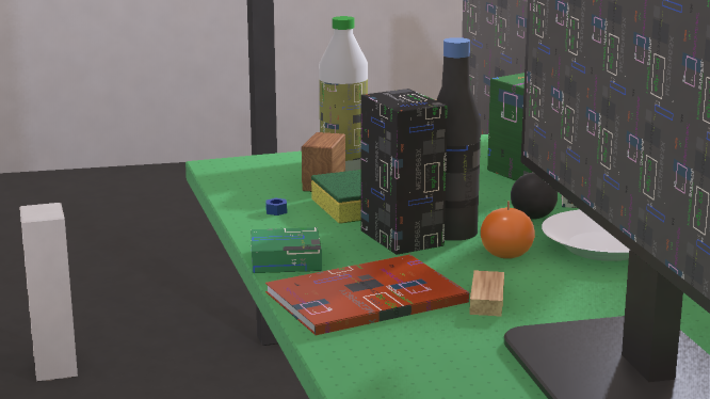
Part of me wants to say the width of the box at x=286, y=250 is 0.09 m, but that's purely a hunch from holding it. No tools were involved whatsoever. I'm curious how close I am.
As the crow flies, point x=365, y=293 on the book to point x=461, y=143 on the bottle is 0.24 m.
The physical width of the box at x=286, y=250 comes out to 0.08 m.
